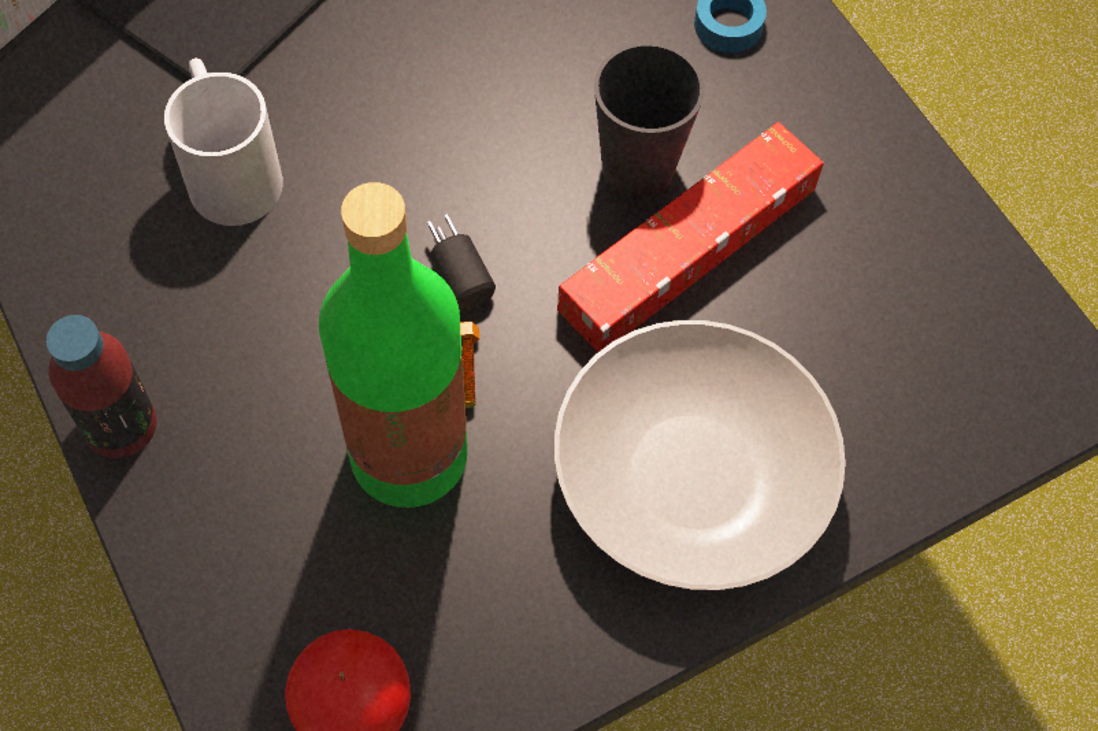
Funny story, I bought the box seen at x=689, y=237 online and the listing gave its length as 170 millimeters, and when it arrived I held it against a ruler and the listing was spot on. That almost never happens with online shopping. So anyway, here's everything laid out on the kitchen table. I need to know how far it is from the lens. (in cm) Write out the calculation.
Real size ≈ 17.0 cm (given)
Opposite edges: (572, 325), (807, 149)
Size in the image = sqrt((807 - 572)^2 + (325 - 149)^2) = 294 px
Focal length ≈ 1550 px
Depth = focal length * real size / size in the image = 1550 * 17.0 / 294 = 89.6 cm
